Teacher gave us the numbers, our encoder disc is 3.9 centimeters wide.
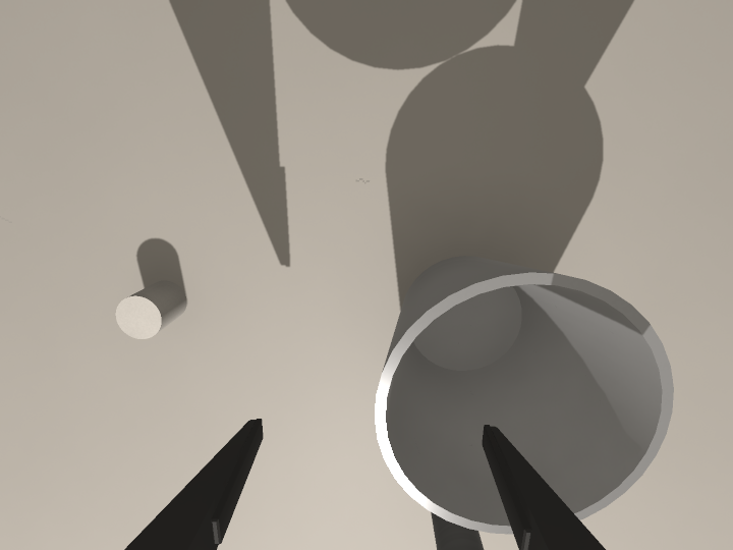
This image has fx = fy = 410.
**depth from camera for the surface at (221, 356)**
The depth is 19.2 centimeters.

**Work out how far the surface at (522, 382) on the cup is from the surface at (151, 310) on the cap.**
Estimated: 15.2 centimeters.

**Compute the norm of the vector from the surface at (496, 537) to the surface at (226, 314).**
About 18.1 centimeters apart.

